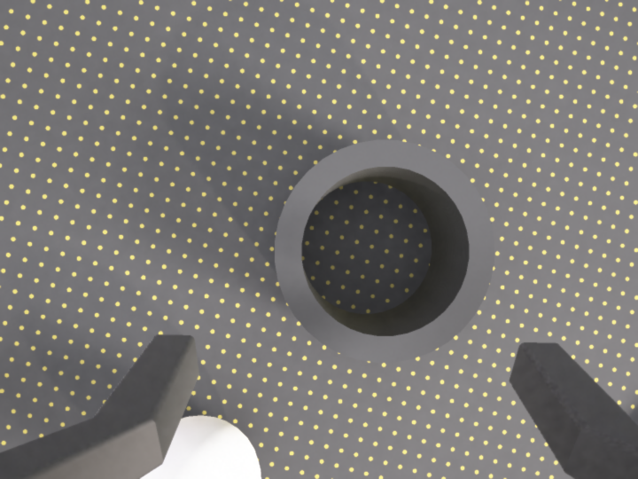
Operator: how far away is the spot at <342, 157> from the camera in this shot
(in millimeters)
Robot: approx. 169 mm
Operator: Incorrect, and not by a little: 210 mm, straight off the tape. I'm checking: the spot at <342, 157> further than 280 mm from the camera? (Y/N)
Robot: N
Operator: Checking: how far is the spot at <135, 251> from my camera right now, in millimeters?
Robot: approx. 262 mm
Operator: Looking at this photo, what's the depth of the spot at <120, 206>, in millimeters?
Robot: approx. 261 mm
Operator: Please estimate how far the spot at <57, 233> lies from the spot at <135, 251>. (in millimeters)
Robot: approx. 53 mm
